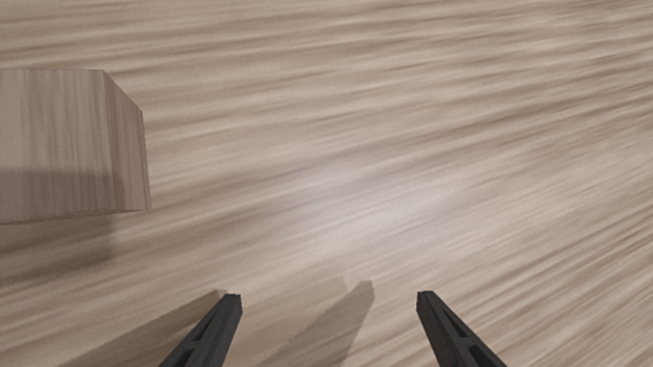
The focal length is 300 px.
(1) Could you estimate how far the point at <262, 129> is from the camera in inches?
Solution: 5.5
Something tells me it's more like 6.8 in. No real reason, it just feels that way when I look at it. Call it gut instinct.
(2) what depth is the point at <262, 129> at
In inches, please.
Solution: 5.5
